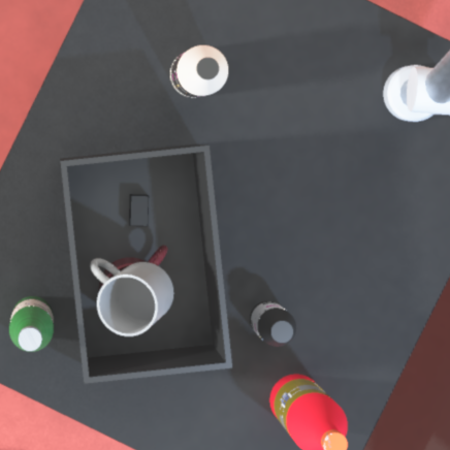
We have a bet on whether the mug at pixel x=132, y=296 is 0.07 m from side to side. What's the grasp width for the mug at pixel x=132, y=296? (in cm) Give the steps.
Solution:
Distance from the camera ≈ 198.6 cm
Edges: (98, 297), (172, 297)
Span in the image = 172 − 98 = 74 px
Focal length ≈ 1470 px
Real span = distance from the camera × span in the image ÷ focal length = 198.6 × 74 ÷ 1470 = 10.0 cm
